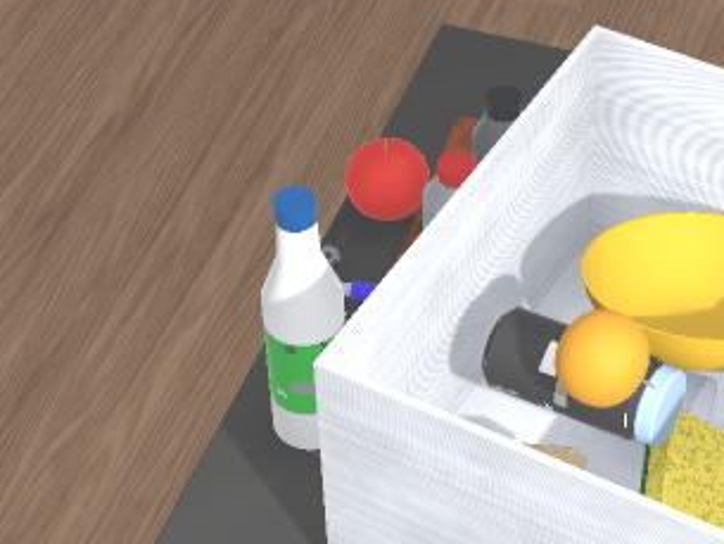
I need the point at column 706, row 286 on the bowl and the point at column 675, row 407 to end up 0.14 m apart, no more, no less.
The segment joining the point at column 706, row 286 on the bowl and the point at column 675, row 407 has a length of 0.15 m.
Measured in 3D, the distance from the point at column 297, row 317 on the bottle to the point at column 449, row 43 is 0.51 m.
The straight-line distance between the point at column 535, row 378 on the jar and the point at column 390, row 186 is 0.31 m.
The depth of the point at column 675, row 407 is 1.62 m.
